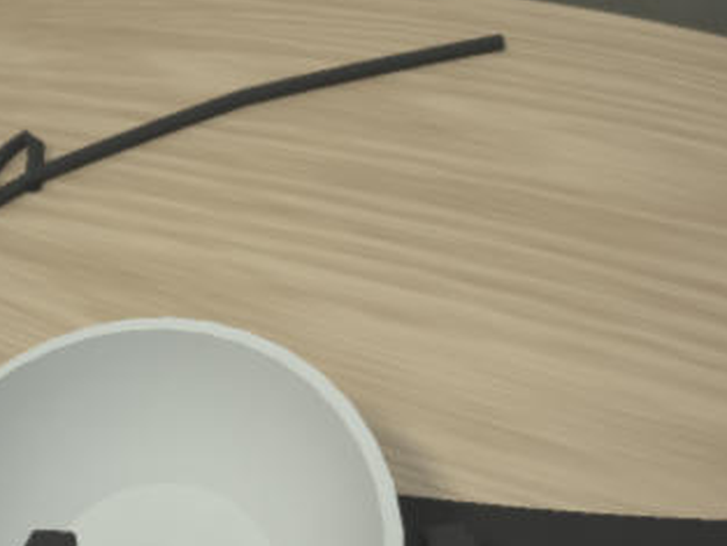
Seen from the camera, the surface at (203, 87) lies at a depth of 27.4 centimeters.
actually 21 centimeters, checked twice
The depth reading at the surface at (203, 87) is 21 centimeters.
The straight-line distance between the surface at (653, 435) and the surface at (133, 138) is 14.5 centimeters.
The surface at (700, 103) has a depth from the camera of 18.8 centimeters.
